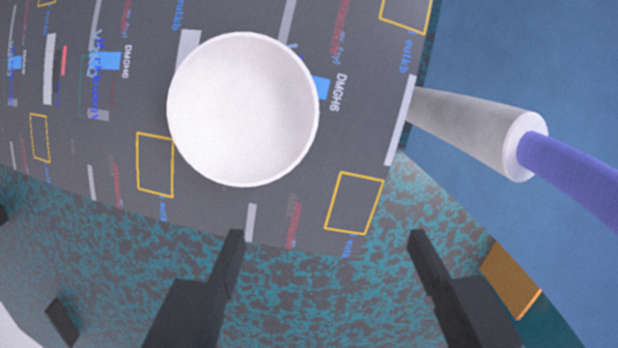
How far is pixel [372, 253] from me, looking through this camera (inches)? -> 47.8 inches
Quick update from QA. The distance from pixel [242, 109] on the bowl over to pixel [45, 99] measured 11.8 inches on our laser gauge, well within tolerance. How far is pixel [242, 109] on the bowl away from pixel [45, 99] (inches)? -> 11.8 inches
